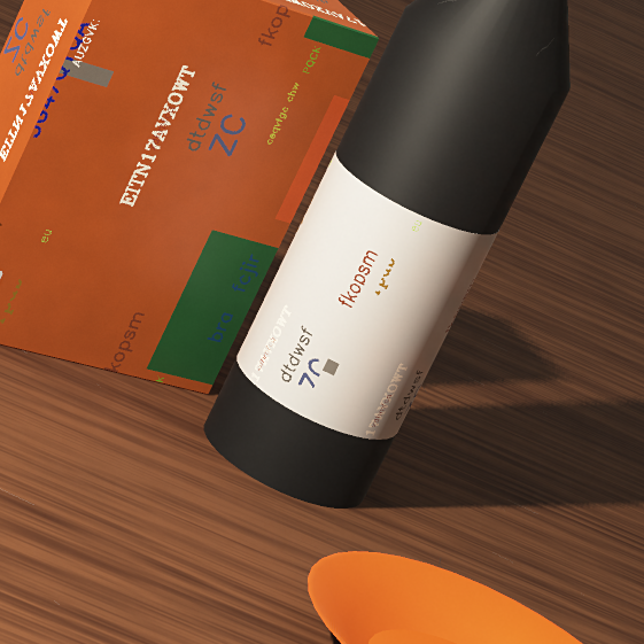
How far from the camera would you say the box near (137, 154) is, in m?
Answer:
About 1.5 m
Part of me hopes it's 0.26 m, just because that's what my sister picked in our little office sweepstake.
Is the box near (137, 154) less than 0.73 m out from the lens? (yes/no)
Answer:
No
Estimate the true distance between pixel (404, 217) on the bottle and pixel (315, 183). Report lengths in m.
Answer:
About 0.6 m
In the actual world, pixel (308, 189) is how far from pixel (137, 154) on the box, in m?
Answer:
About 0.54 m
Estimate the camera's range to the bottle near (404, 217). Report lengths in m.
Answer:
About 1.46 m
